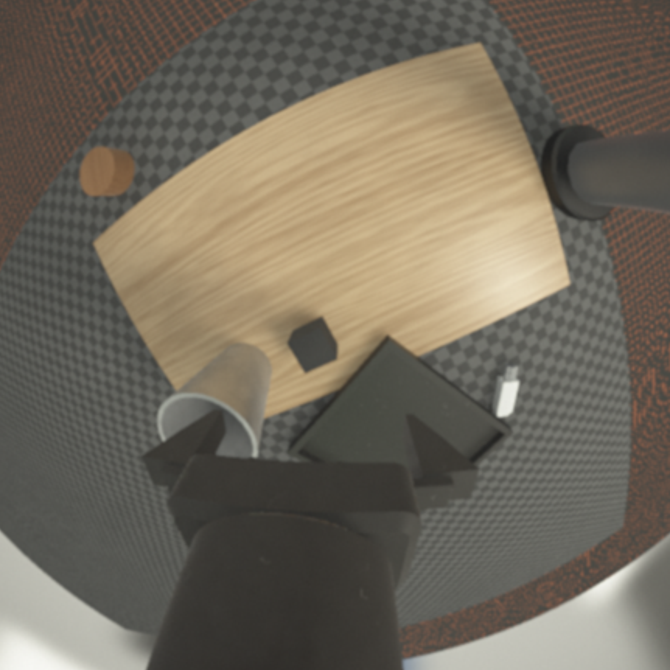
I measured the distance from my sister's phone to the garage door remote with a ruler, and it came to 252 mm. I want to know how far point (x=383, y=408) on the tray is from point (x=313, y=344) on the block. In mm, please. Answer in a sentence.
The direct distance between point (x=383, y=408) on the tray and point (x=313, y=344) on the block works out to 103 mm.
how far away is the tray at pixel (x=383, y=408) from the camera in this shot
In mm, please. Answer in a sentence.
The distance between the lens and the tray at pixel (x=383, y=408) is 310 mm.
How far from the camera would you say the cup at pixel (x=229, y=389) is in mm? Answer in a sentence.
The depth at the cup at pixel (x=229, y=389) is 208 mm.
